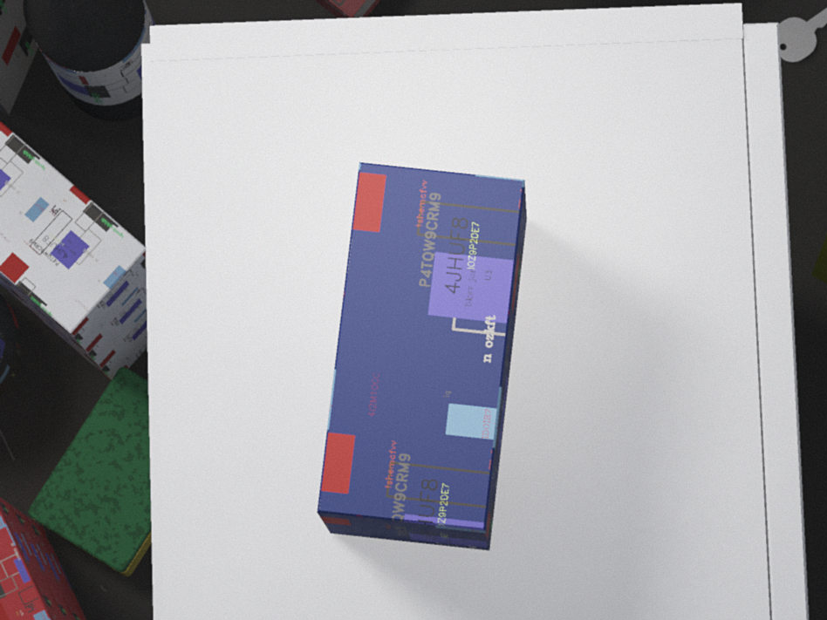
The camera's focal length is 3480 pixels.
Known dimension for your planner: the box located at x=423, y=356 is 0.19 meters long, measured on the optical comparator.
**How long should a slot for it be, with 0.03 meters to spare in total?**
0.22 meters

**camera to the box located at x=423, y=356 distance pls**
about 1.72 meters

